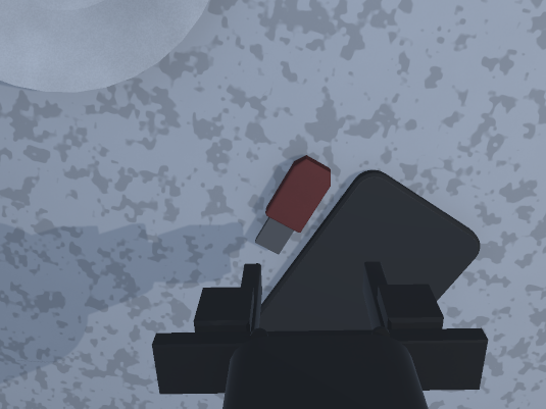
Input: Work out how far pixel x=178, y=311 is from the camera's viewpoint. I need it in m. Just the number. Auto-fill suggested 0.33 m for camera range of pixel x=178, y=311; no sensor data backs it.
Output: 0.283
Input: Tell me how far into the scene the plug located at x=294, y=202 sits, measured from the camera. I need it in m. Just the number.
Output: 0.242
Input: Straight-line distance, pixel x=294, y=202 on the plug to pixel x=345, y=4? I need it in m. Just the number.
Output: 0.096
